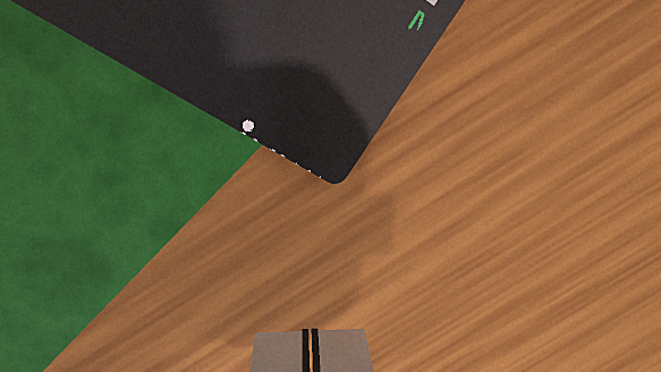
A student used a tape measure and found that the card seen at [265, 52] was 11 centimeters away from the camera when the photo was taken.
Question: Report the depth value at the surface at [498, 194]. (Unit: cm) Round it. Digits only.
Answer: 13

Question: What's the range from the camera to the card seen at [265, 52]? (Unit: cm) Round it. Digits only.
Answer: 11

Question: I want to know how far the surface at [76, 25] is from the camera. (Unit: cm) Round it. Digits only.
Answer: 10

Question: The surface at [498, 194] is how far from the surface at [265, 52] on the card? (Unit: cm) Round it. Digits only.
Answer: 5

